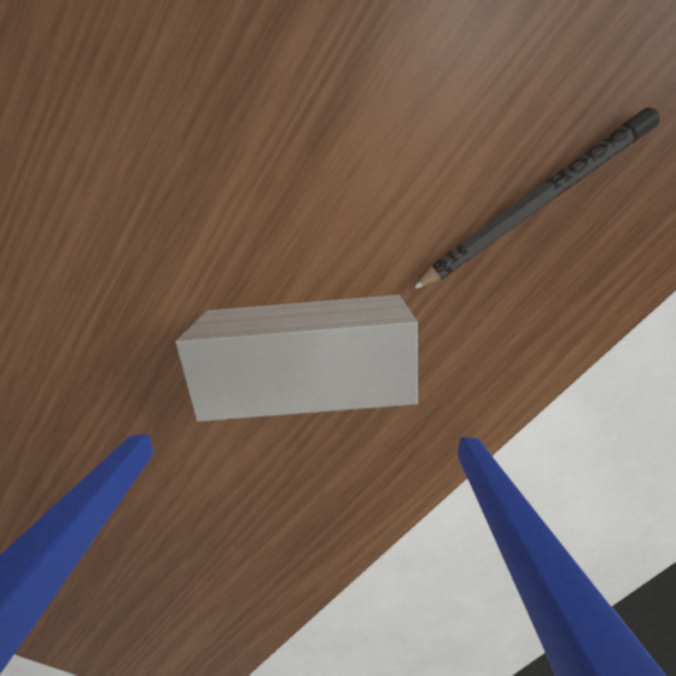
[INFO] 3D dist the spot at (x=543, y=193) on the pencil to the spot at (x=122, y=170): 15.9 cm
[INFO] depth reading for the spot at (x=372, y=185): 14 cm
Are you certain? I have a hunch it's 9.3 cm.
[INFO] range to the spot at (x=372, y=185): 14 cm
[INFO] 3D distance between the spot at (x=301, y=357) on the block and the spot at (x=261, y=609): 20.2 cm
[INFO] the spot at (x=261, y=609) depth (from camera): 23.3 cm
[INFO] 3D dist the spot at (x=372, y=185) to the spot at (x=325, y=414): 10.6 cm
